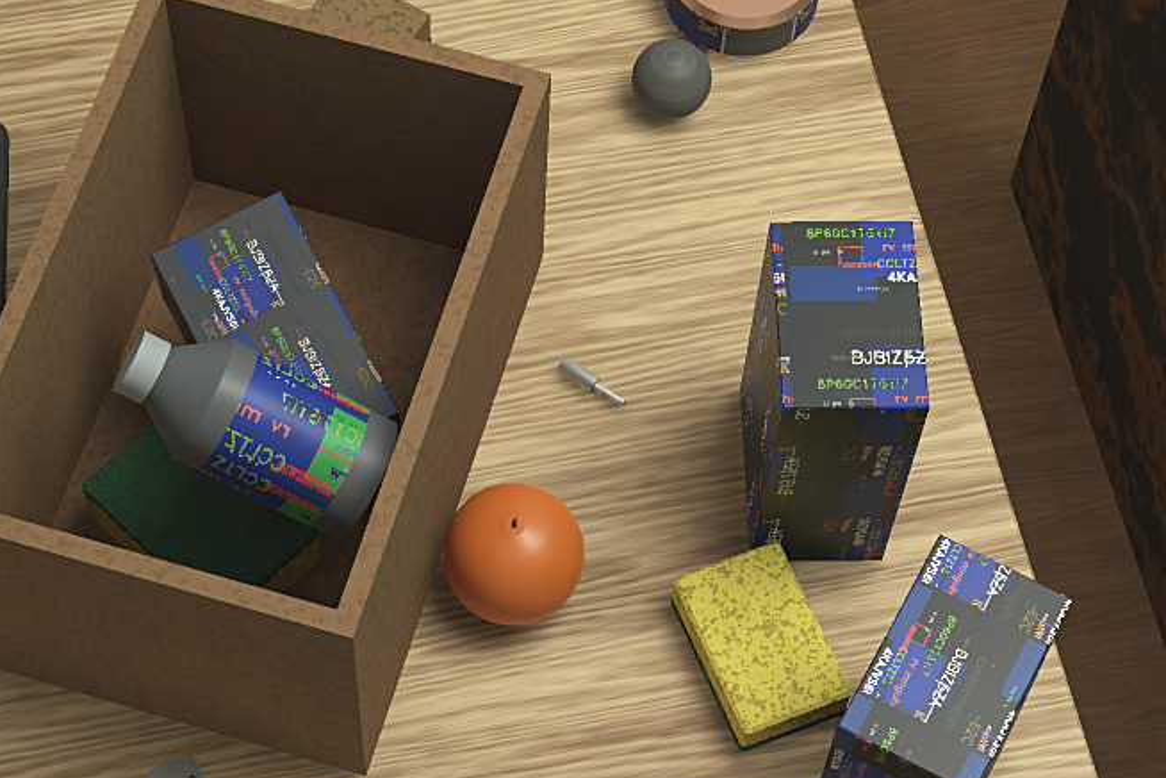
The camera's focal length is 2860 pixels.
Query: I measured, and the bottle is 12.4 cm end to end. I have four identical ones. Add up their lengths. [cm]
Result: 49.6 cm
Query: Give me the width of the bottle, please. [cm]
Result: about 5.8 cm
